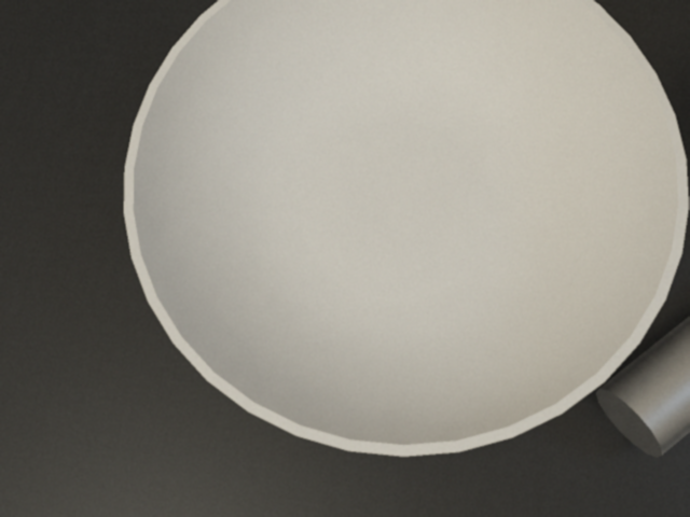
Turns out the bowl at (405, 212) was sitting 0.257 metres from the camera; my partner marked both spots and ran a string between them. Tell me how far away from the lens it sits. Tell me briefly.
That's 0.257 metres.

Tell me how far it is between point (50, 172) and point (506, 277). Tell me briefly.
It comes to 0.196 metres.

